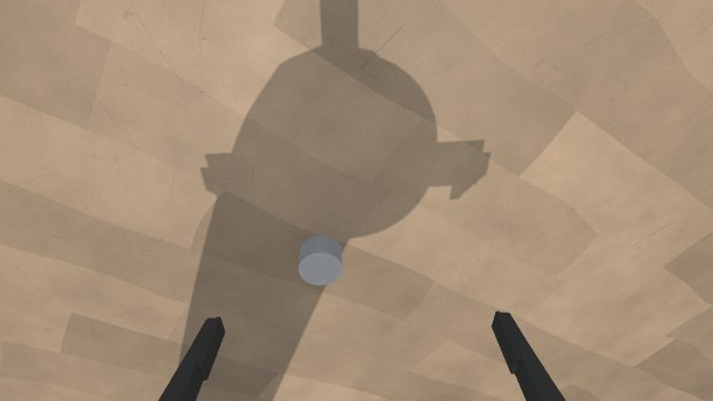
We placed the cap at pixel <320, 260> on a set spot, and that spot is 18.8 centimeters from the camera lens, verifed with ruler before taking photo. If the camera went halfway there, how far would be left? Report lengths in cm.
9.4

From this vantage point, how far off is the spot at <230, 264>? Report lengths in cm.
20.5

